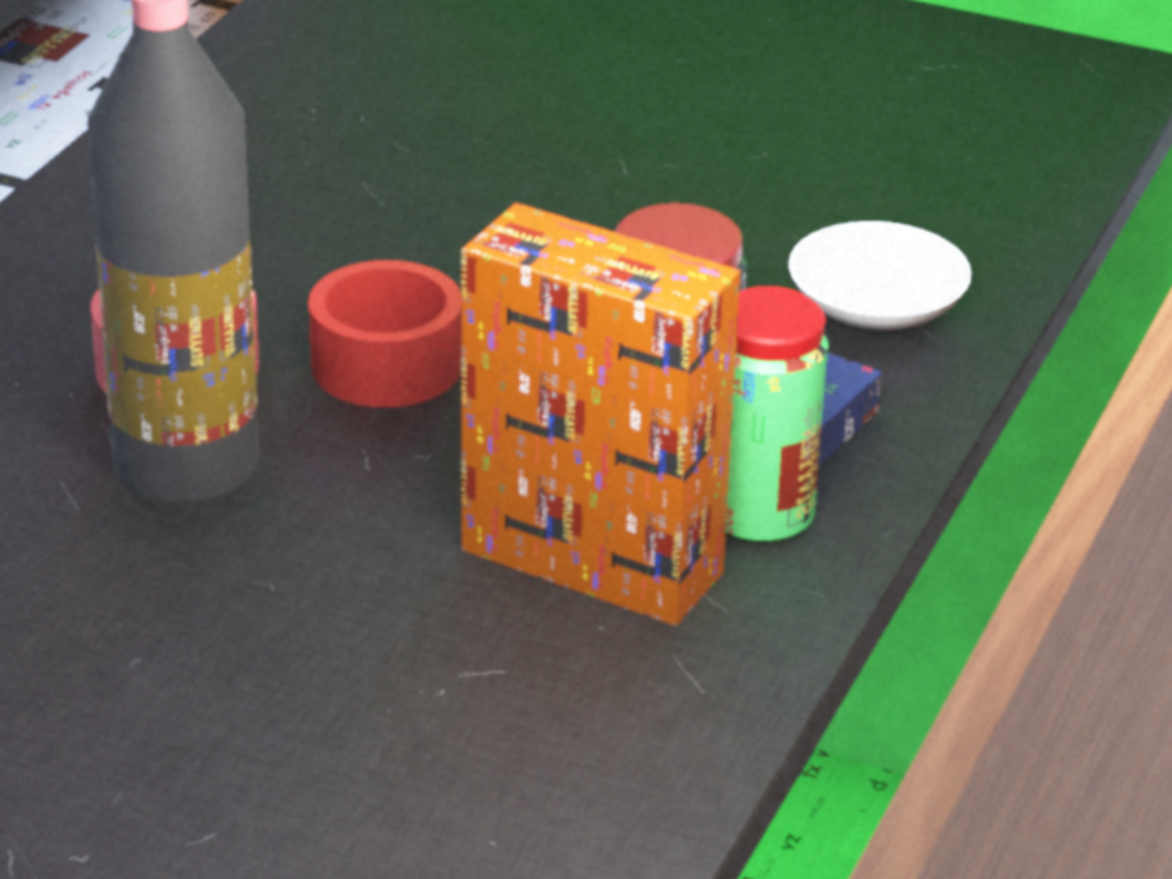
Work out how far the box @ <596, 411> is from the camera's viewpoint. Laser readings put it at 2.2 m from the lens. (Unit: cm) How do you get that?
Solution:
Distance from the camera = 220.0 cm, as given
There's nothing to calculate: the depth is 220.0 cm.
